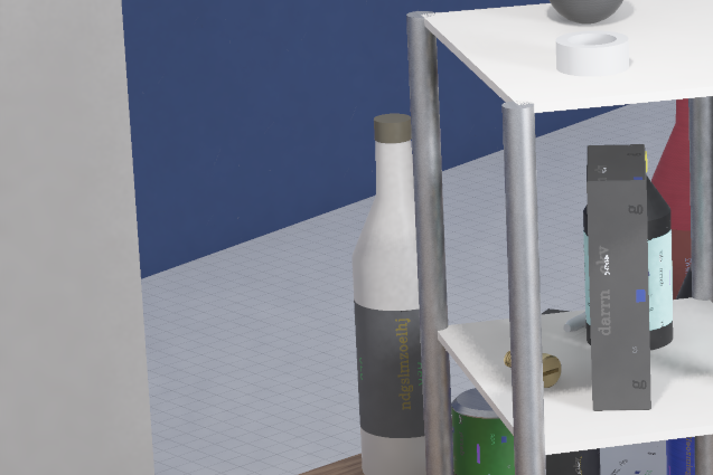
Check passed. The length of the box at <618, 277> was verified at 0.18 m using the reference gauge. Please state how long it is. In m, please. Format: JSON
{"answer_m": 0.18}
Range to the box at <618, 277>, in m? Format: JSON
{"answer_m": 2.3}
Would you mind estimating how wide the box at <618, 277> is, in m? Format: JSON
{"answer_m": 0.04}
